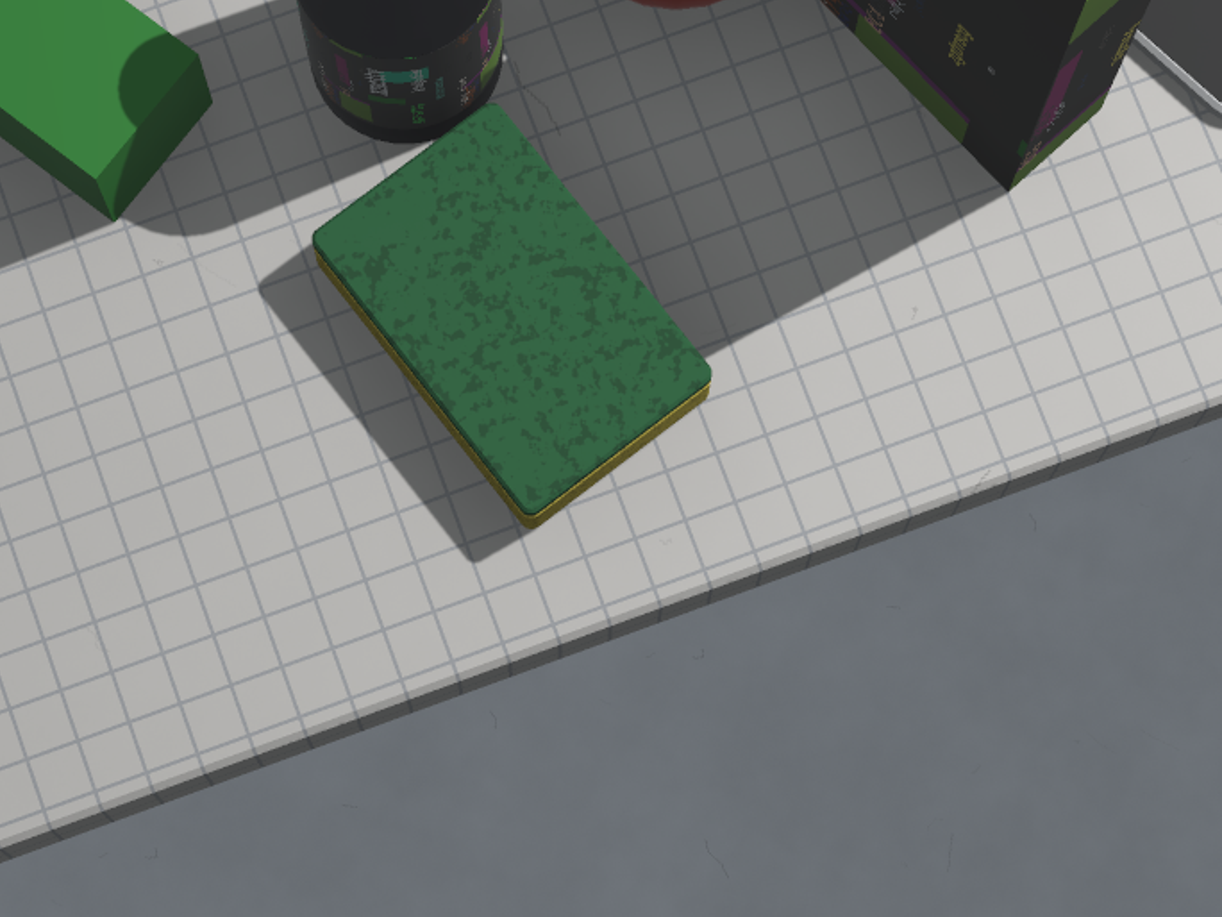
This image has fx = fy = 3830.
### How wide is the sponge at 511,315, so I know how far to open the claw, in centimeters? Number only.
6.9

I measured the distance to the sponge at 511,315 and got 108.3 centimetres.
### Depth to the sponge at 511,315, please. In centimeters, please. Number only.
108.3

